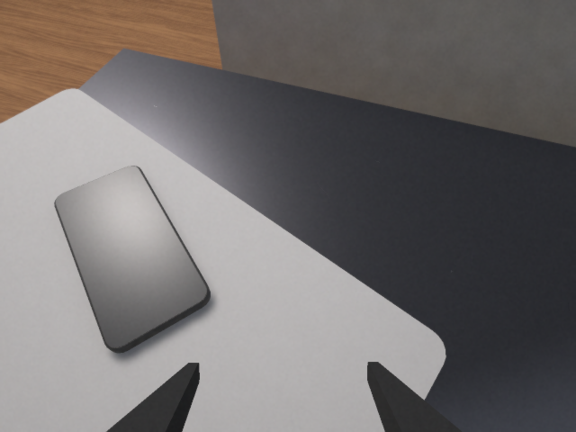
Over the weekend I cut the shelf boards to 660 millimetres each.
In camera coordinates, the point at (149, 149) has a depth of 365 millimetres.
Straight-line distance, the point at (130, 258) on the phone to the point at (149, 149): 128 millimetres.
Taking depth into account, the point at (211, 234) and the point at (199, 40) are 1672 millimetres apart.
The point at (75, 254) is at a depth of 287 millimetres.
